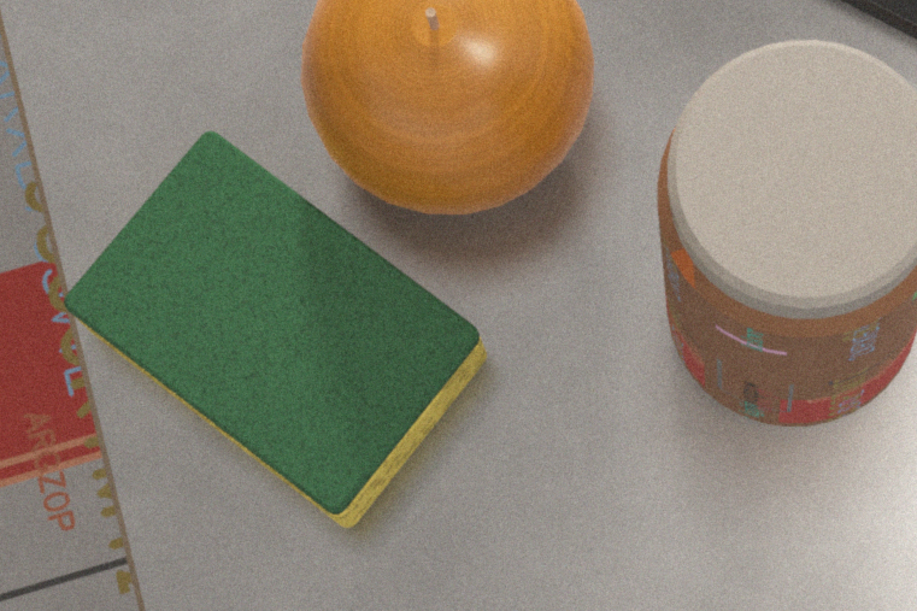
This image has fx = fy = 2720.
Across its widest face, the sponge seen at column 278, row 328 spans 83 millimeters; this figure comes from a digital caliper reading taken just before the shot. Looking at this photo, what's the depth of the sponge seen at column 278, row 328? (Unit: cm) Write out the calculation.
True size ≈ 8.3 cm (your figure)
Opposite edges: (204, 420), (348, 233)
Apparent size = √((348 − 204)² + (420 − 233)²) = 236 px
Depth = focal length × true size ÷ apparent size = 2720 × 8.3 ÷ 236 = 95.7 cm
